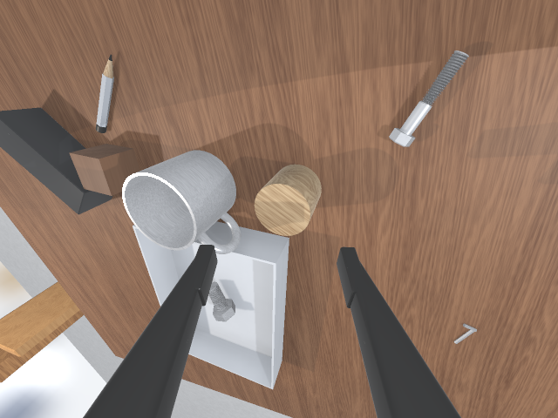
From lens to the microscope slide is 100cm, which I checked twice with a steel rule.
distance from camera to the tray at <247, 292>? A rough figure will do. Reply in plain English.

36cm from the camera.

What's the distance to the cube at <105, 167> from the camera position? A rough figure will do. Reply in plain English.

That's 27cm.

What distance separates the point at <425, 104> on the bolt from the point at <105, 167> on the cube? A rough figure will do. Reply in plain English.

That's roughly 33cm.

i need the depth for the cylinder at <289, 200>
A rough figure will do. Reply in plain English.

Depth: 20cm.

